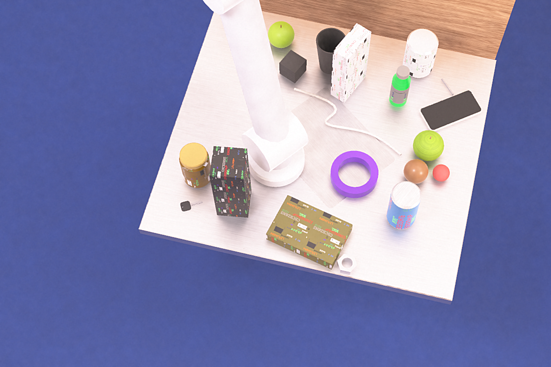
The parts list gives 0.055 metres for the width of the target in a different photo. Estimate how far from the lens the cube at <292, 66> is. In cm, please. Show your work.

Actual span ≈ 6.0 cm
Opposite edges: (282, 59), (303, 73)
Span in the image = √((303 − 282)² + (73 − 59)²) = 25 px
Focal length ≈ 940 px
Depth = focal length × actual span / span in the image = 940 × 6.0 / 25 = 225.6 cm
